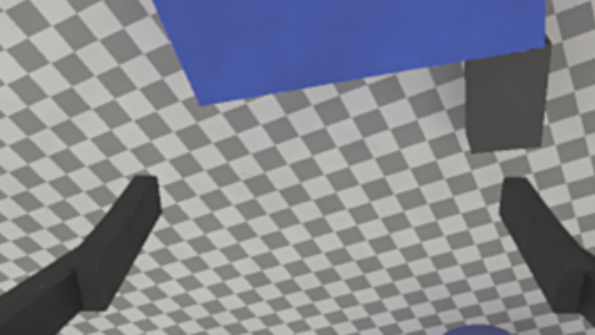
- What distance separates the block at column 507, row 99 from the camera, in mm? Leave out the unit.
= 237
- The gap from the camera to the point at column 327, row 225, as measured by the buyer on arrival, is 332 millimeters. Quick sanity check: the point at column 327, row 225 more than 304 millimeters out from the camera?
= yes
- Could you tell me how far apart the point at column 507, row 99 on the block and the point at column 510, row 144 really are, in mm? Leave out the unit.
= 28
